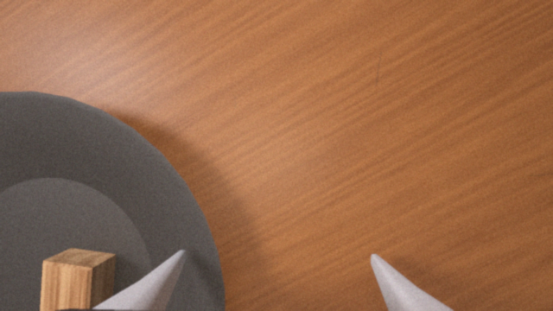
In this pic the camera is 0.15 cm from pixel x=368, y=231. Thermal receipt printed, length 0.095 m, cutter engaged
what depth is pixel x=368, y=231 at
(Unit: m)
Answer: I think there's been a mix-up: it looks like 0.146 m, not 0.15 cm.
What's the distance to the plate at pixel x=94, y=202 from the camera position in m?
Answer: 0.155 m
